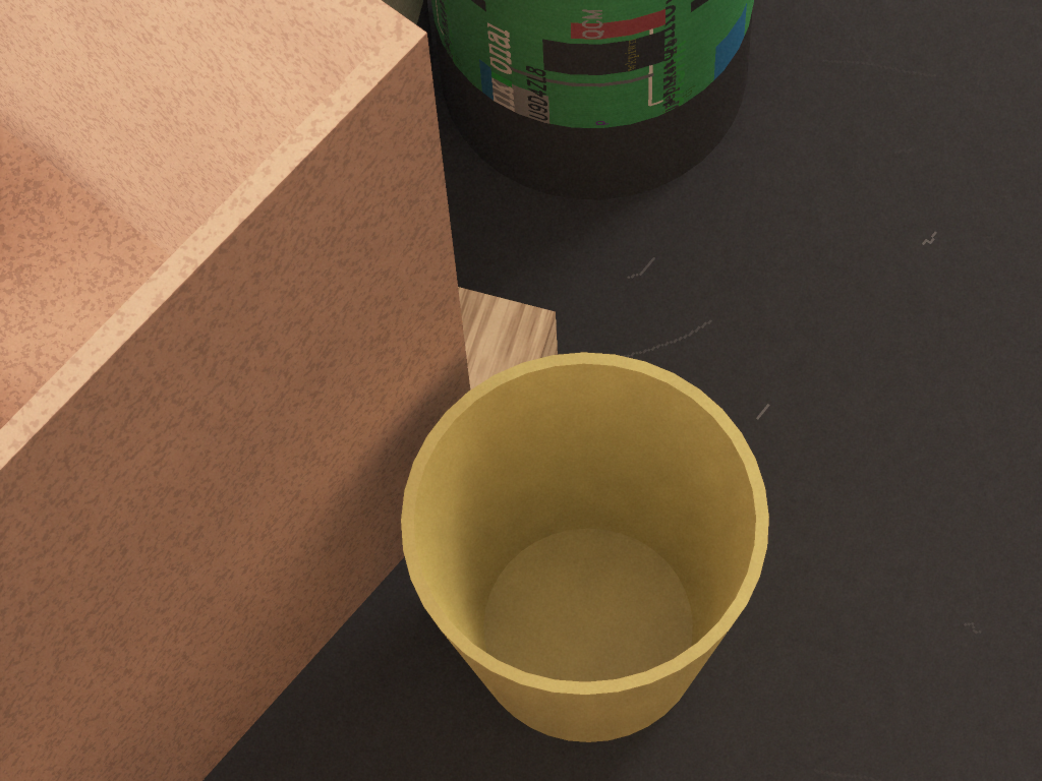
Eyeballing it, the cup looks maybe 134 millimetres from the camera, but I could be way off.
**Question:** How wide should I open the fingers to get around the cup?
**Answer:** About 85 millimetres.

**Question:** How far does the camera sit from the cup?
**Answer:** About 707 millimetres.

